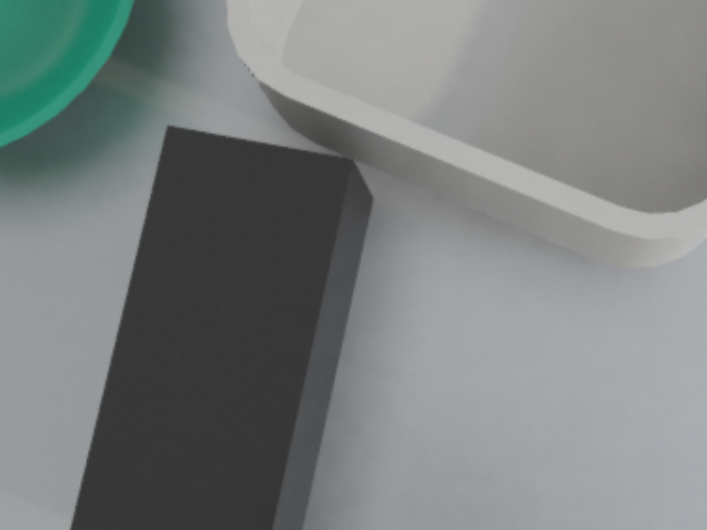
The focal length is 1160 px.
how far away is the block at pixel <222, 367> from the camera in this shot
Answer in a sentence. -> The distance between the lens and the block at pixel <222, 367> is 23.7 centimeters.
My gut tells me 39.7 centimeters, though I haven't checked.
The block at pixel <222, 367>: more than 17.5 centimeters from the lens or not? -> Yes
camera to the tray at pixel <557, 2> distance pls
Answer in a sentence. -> The tray at pixel <557, 2> sits 27.8 centimeters from the camera.
